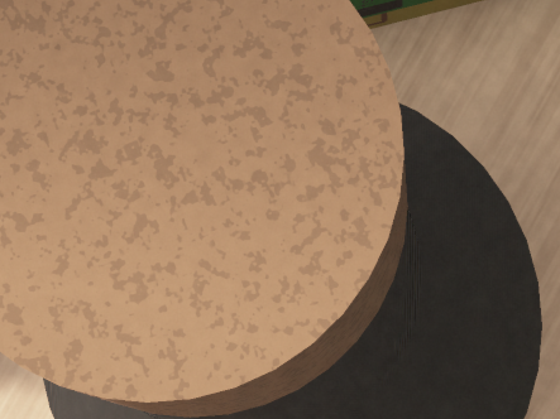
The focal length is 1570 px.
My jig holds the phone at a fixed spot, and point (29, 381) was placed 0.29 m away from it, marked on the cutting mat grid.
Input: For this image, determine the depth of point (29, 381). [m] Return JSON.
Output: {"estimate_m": 0.29}
